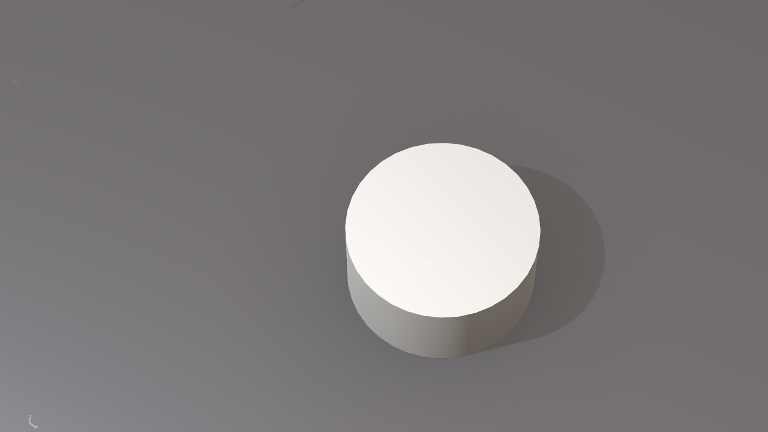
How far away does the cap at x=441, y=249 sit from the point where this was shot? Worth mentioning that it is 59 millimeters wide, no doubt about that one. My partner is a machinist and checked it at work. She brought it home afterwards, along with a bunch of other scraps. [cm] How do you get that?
True size = 5.9 cm (given)
Opposite edges: (346, 241), (536, 260)
Size in the image = sqrt((536 - 346)^2 + (260 - 241)^2) = 191 px
Focal length ≈ 2120 px
Distance from the camera = focal length * true size / size in the image = 2120 * 5.9 / 191 = 65.5 cm
